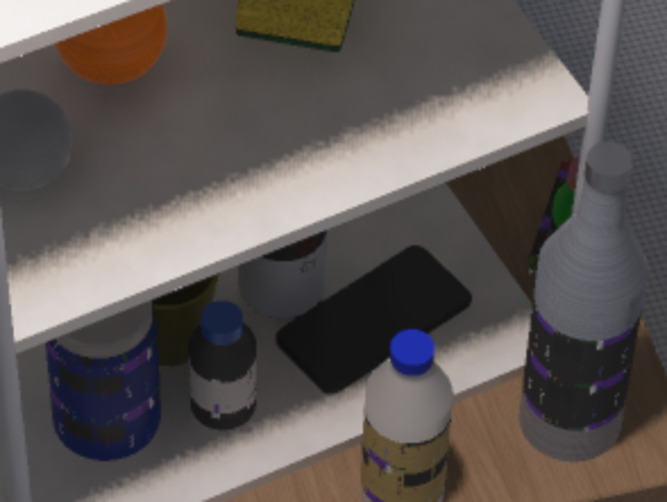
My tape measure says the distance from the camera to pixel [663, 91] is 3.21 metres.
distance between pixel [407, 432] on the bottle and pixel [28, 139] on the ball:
0.34 metres.
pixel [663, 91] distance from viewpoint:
3.21 metres.
